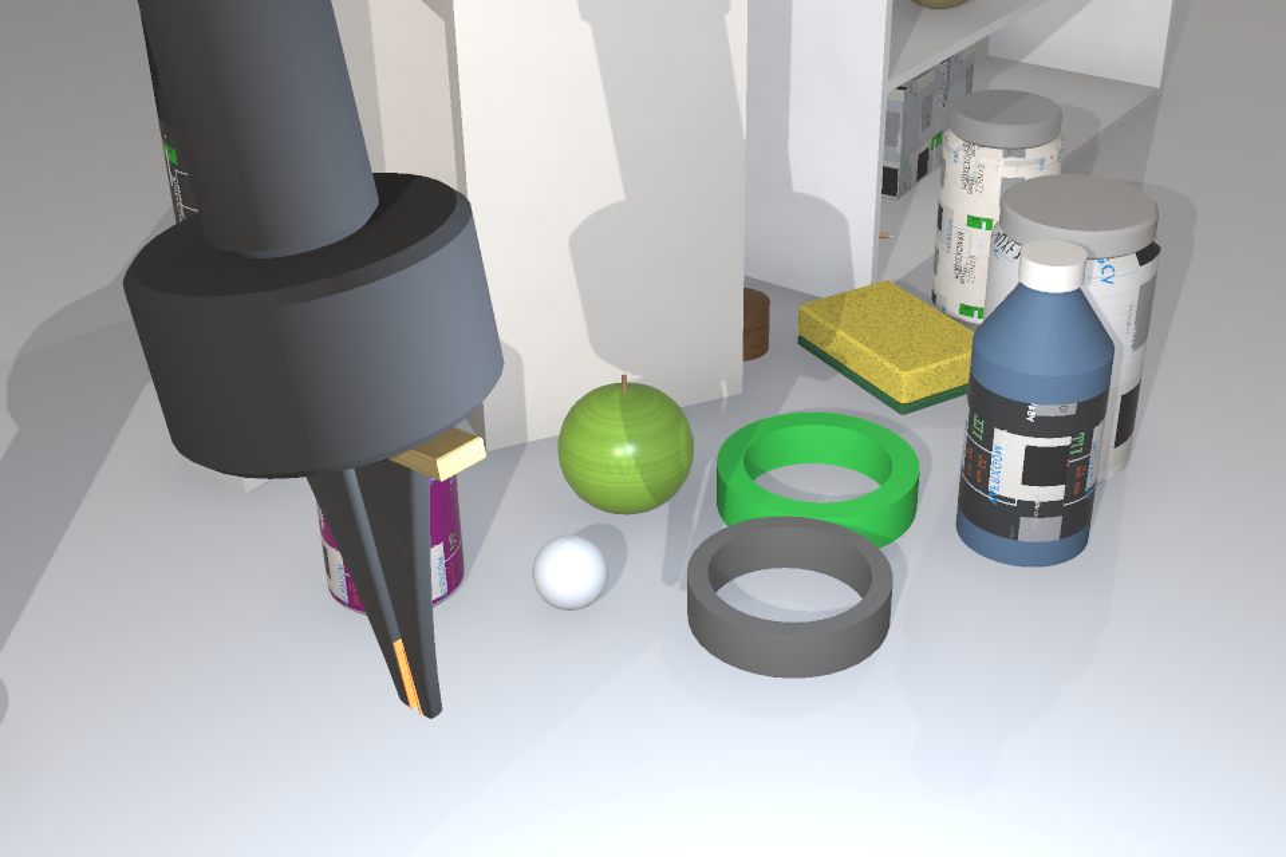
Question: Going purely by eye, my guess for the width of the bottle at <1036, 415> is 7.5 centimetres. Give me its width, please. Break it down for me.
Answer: Depth ≈ 79.9 cm
Edge pixels: (968, 395), (1105, 410)
Size in pixels = √((1105 − 968)² + (410 − 395)²) = 138 px
Focal length ≈ 1700 px
Physical size = depth × size in pixels ÷ focal length = 79.9 × 138 ÷ 1700 = 6.5 cm
